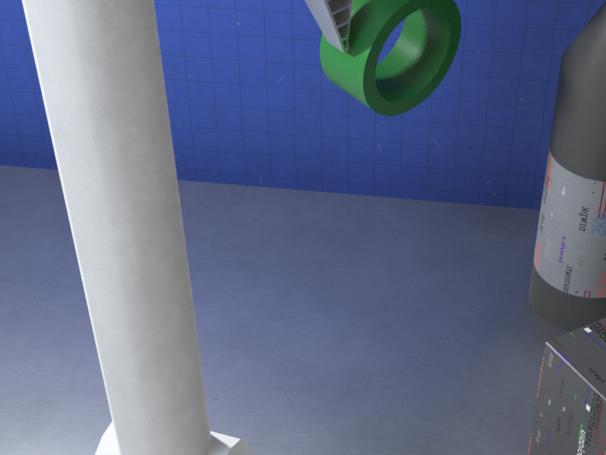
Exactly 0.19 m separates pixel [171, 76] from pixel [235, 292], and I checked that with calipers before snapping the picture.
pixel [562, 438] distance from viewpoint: 0.508 m
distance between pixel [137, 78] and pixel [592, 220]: 0.406 m
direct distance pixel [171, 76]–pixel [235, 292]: 0.19 m
